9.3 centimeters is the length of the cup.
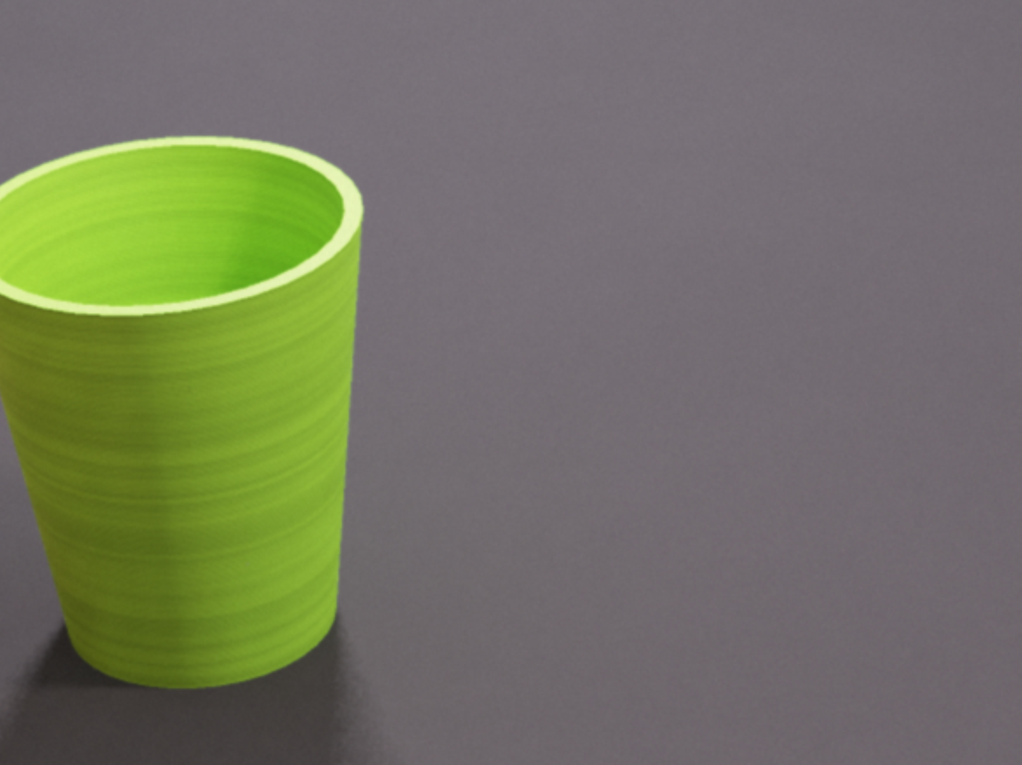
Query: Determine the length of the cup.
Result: No need to estimate: it's 9.3 centimeters.
